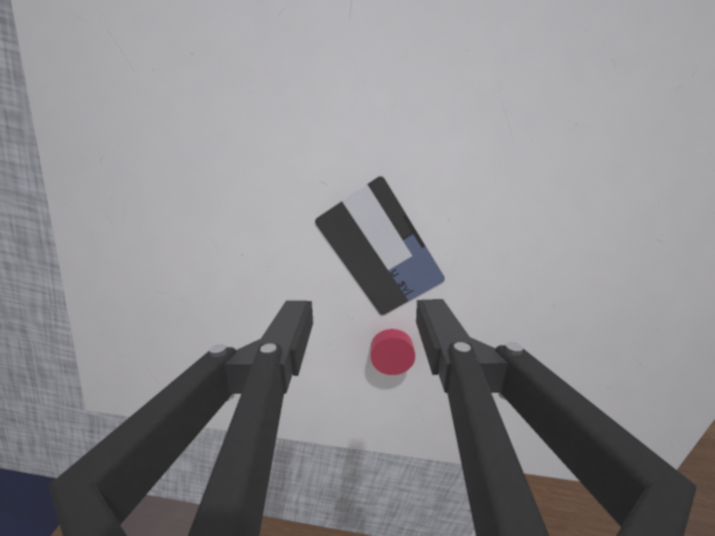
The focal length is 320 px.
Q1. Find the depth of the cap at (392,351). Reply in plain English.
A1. Its depth is about 232 millimetres.

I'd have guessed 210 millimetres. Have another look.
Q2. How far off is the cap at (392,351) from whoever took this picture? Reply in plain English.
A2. Roughly 232 millimetres.

